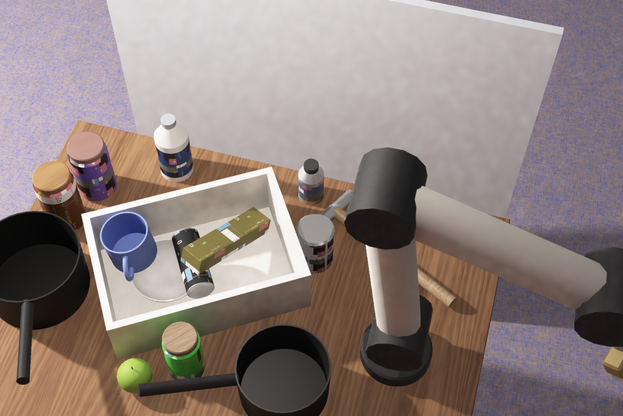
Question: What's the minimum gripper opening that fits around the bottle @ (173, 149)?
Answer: 0.07 m

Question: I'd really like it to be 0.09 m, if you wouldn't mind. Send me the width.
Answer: 0.07 m

